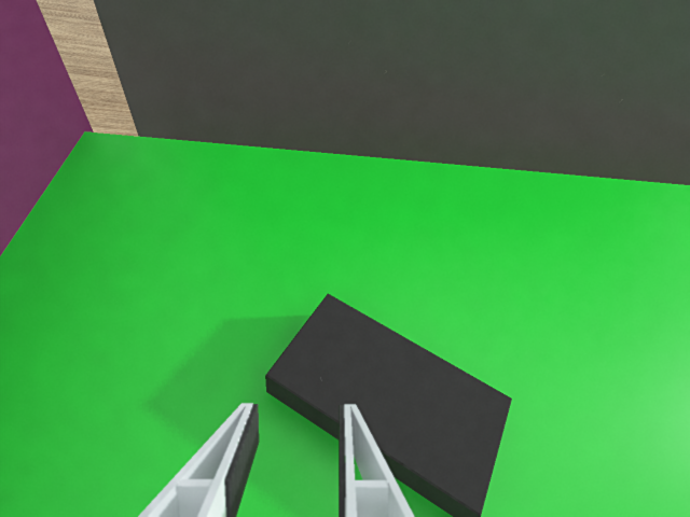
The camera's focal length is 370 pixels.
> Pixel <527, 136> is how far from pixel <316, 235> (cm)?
38
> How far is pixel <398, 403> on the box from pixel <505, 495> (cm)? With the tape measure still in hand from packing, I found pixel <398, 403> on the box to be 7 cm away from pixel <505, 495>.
7
